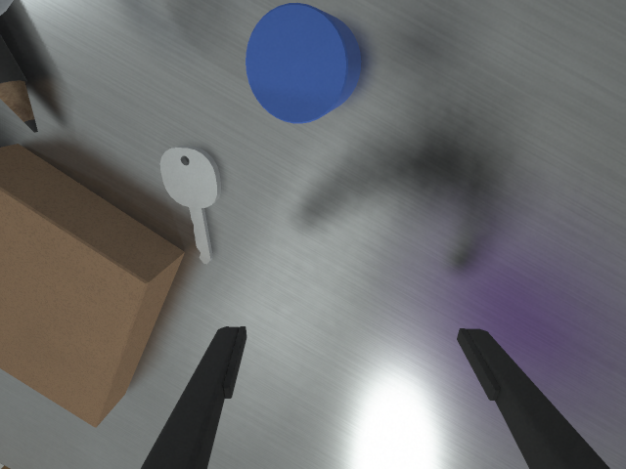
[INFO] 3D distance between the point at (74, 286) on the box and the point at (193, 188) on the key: 75 mm.
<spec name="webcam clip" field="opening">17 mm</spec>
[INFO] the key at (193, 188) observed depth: 140 mm.
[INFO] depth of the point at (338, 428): 194 mm.
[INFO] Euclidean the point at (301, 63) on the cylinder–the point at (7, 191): 136 mm.
